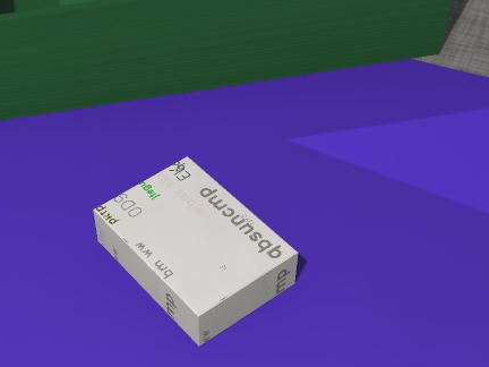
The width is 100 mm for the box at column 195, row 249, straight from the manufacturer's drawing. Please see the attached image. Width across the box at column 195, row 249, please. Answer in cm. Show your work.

Actual span ≈ 10.0 cm (from the question)
There's nothing to calculate: the width is 10.0 cm.
